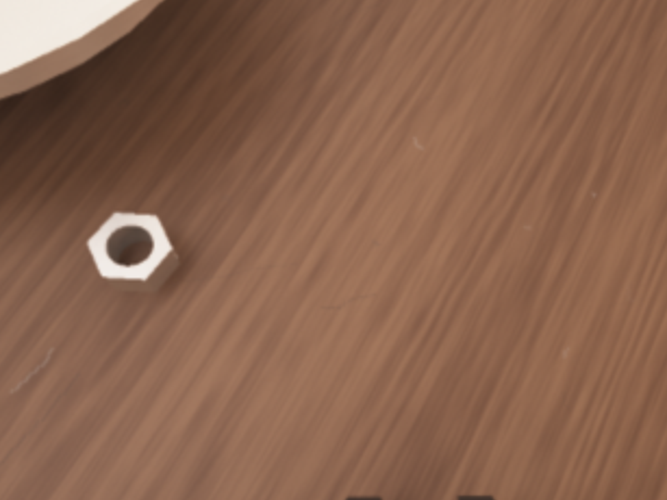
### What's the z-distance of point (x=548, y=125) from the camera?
About 0.179m

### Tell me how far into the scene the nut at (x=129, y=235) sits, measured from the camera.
About 0.161m

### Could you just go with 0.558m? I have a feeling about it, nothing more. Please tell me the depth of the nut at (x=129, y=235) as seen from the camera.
About 0.161m

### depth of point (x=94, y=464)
About 0.141m

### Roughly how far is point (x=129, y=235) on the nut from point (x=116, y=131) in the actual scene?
About 0.033m

